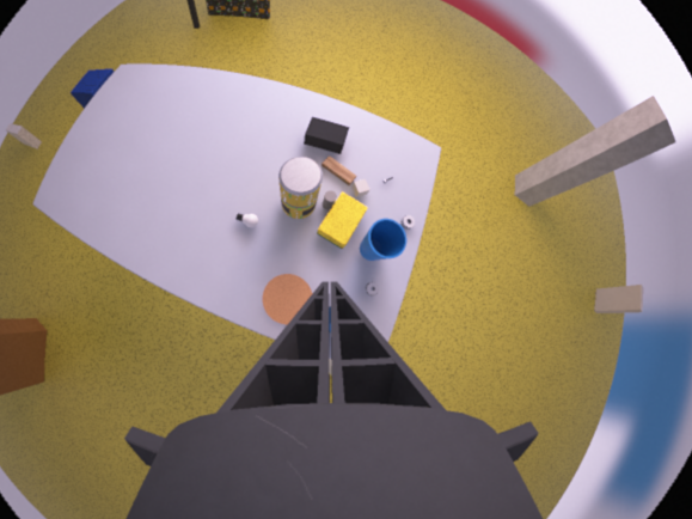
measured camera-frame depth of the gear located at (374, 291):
464 mm
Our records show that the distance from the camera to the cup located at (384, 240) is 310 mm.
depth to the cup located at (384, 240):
310 mm
